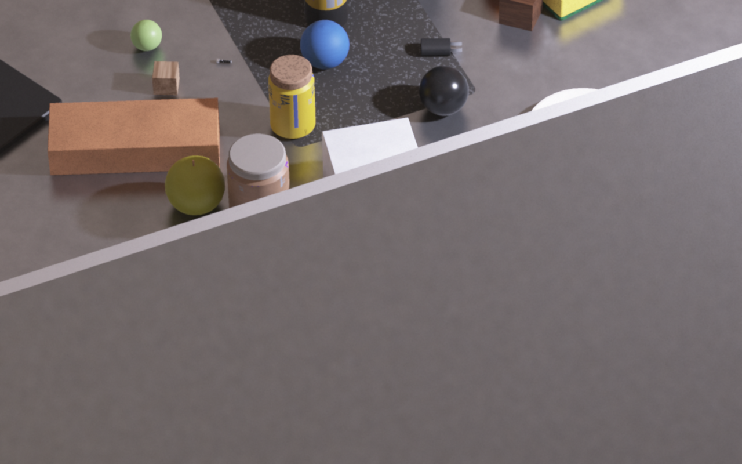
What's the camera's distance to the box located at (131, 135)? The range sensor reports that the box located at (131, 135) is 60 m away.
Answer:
Roughly 4.19 m. The 60 m figure must have the wrong number or unit.
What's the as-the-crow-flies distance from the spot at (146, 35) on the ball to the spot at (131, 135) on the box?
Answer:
Somewhere around 0.2 m.
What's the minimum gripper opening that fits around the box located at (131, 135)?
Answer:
Something like 0.1 m.
